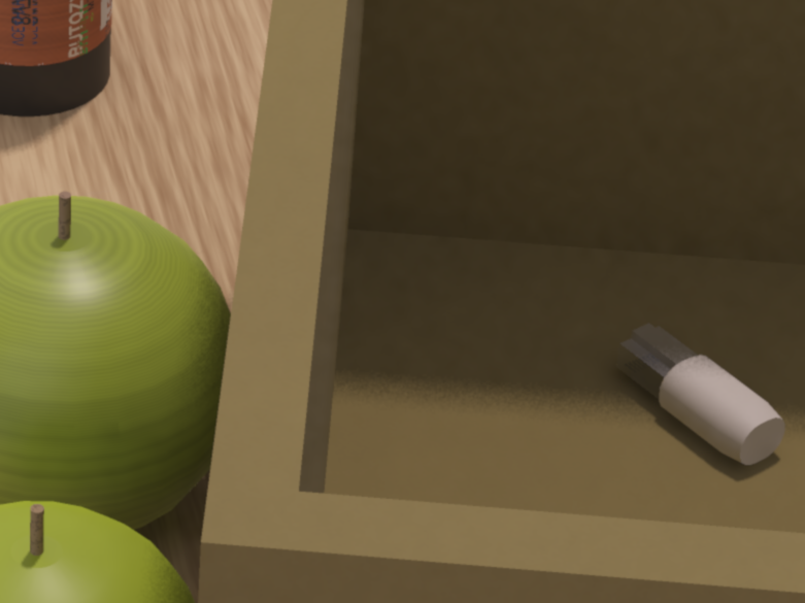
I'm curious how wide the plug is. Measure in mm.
14
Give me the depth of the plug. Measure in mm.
756
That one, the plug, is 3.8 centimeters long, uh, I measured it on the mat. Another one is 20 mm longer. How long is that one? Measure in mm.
58
